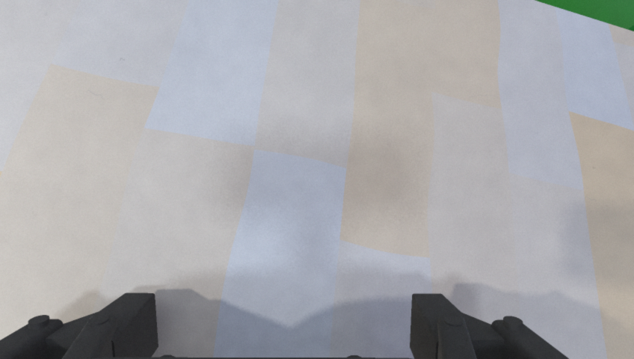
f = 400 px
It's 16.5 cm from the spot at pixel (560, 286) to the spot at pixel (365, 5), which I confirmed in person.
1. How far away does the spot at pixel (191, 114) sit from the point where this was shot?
16.5 cm
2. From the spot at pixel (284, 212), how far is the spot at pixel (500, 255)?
9.8 cm
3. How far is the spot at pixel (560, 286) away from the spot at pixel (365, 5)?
16.5 cm
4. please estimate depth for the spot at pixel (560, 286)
18 cm
